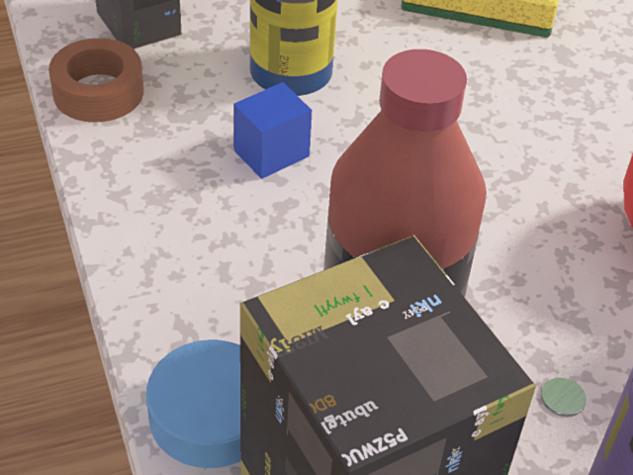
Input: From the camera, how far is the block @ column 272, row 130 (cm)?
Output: Roughly 59.9 cm
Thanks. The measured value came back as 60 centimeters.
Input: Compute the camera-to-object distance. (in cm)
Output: 60 cm
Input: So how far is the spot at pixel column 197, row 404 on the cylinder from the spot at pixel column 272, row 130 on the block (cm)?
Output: Roughly 16.7 cm
